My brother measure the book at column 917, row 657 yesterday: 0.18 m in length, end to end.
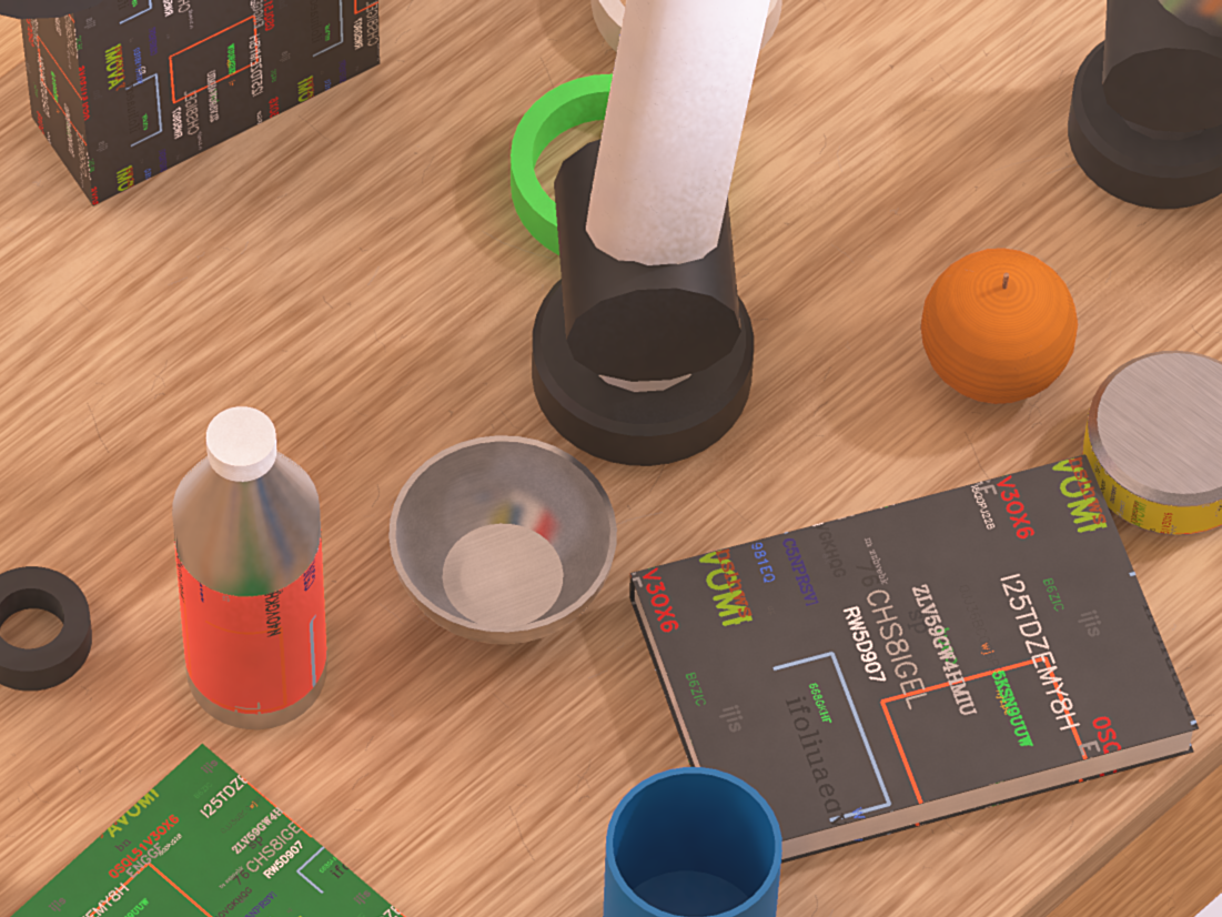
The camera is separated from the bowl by 2.18 m.
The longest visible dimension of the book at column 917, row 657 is 0.18 m.
